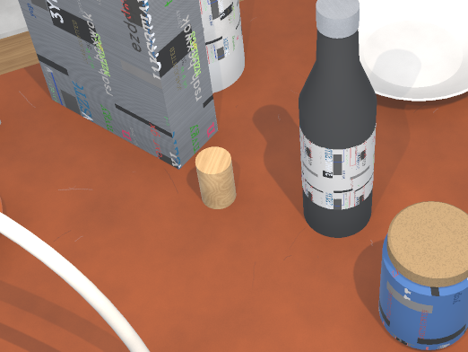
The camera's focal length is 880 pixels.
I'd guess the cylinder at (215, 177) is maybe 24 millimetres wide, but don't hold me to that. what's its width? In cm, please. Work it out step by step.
Distance ≈ 75.4 cm
Opposite edges: (198, 180), (232, 175)
Apparent span = sqrt((232 - 198)^2 + (180 - 175)^2) = 34 px
Real span = distance * apparent span / focal length = 75.4 * 34 / 880 = 2.9 cm
